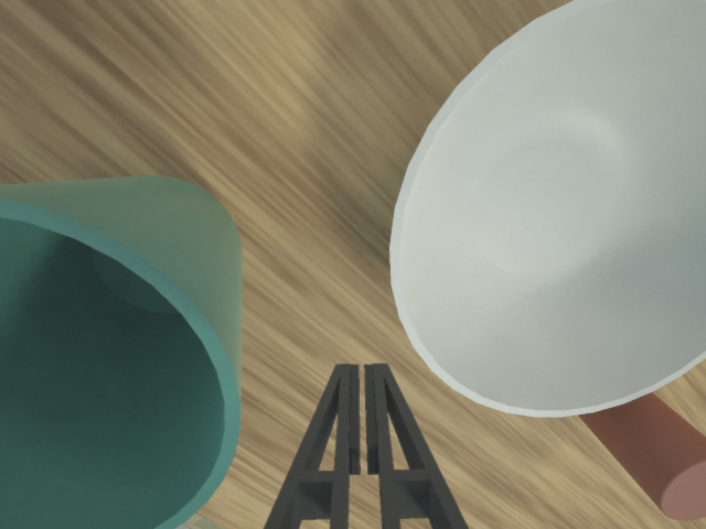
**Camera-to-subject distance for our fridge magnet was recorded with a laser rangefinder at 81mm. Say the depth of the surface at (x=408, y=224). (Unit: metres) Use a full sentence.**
The z-distance from the camera to the surface at (x=408, y=224) is 0.134 m.

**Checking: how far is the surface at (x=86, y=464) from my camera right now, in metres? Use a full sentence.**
The distance between the lens and the surface at (x=86, y=464) is 0.106 m.

